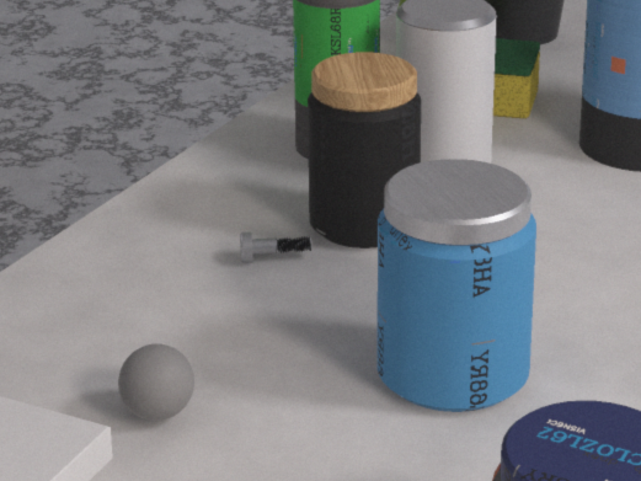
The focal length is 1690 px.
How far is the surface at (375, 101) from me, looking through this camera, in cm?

101.9

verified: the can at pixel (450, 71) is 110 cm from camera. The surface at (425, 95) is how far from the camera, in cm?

111.2

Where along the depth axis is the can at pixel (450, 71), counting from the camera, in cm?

110

